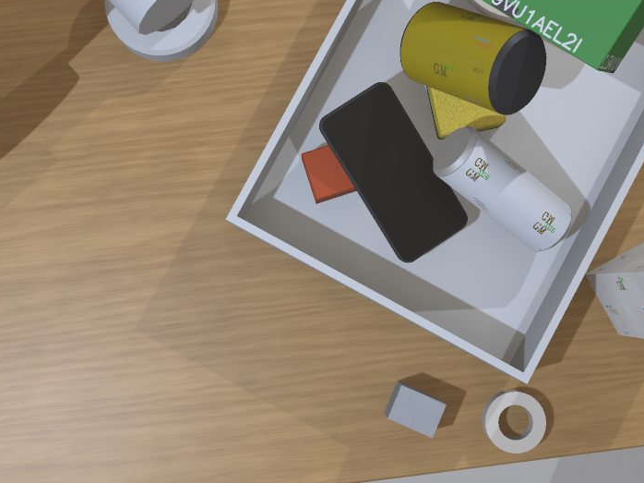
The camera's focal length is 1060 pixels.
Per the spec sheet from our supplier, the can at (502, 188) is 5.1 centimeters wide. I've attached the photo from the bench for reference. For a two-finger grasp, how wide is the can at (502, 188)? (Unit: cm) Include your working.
True size = 5.1 cm, as given
Answer: 5.1 cm
